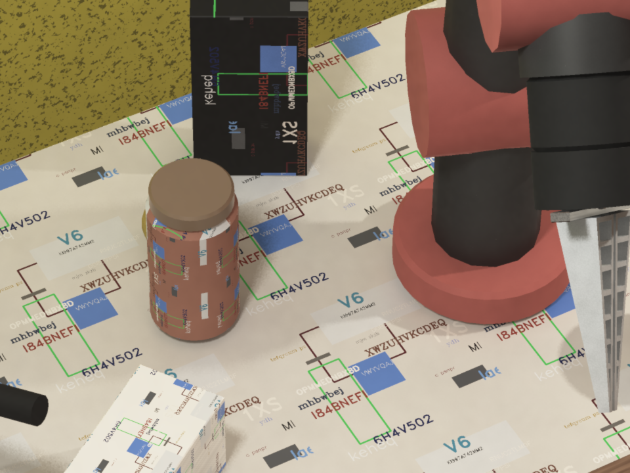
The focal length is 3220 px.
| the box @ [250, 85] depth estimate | 2.41 meters |
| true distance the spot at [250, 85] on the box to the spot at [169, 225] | 0.18 meters |
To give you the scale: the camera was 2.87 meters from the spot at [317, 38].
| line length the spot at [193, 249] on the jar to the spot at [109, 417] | 0.13 meters |
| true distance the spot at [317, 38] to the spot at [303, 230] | 0.65 meters |
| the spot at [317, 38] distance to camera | 2.87 meters |
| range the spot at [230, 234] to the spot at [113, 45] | 0.66 meters |
